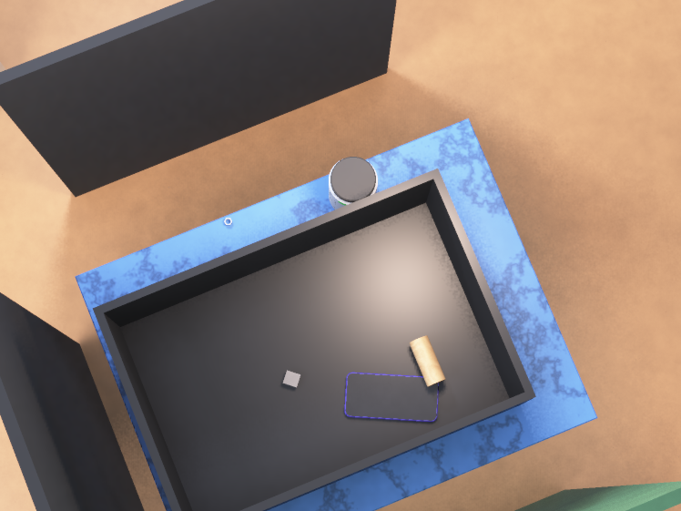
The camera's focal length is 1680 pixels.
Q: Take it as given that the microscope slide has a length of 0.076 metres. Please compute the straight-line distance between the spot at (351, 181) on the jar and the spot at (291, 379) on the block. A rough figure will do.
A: 0.4 metres.
